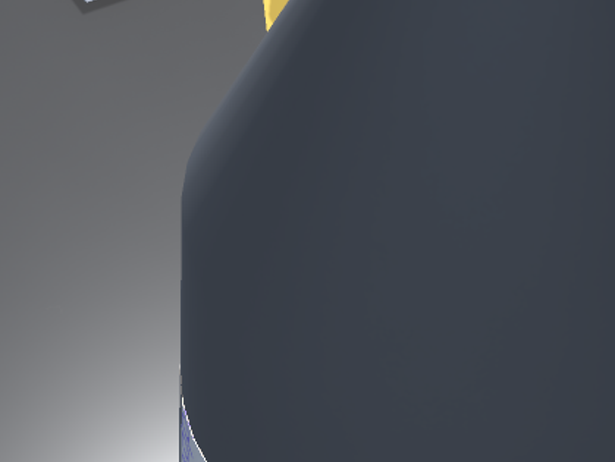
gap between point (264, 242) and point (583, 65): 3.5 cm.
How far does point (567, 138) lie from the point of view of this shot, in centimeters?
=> 17.2 cm
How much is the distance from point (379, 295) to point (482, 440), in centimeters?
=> 1.7 cm
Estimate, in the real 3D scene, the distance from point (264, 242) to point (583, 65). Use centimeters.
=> 3.5 cm
